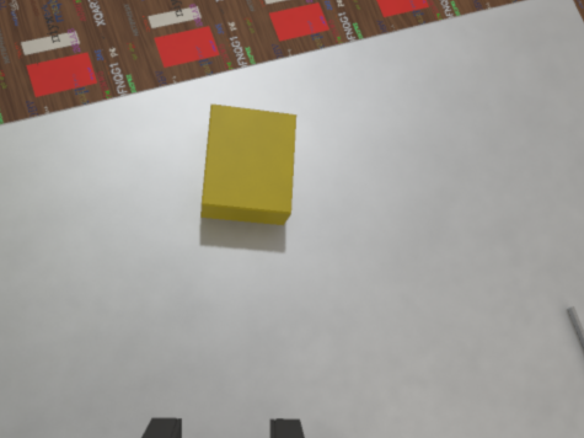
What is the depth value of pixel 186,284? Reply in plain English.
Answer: That's 283 millimetres.
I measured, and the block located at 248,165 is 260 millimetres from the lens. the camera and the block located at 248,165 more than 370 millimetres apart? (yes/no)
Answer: No.
